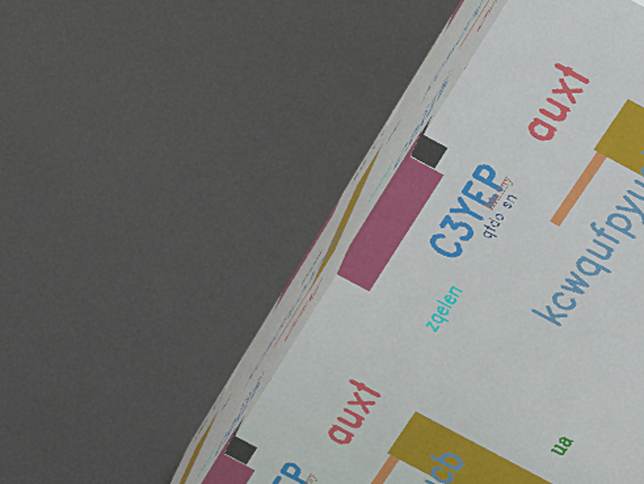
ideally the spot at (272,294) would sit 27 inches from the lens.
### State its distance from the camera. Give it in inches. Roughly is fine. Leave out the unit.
31

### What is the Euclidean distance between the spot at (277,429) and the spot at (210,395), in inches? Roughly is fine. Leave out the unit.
5

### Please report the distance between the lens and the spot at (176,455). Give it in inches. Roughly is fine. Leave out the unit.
29

